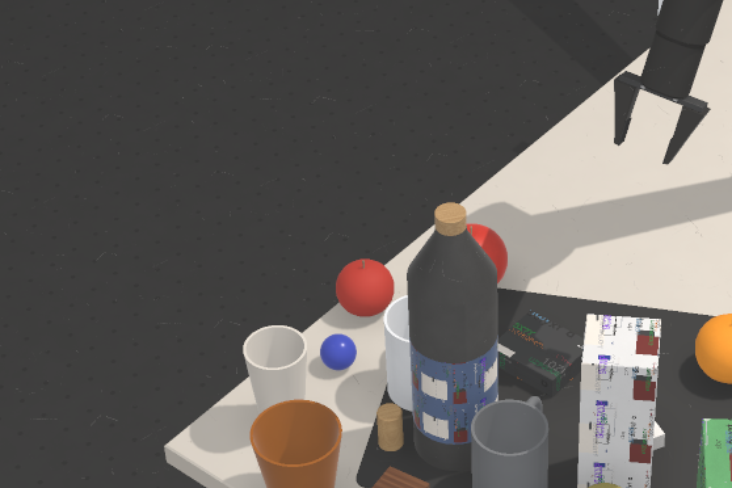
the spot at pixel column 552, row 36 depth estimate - 3.91 metres
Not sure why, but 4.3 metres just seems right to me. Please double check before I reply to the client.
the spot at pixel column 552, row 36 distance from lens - 3.91 metres
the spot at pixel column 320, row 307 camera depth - 3.37 metres
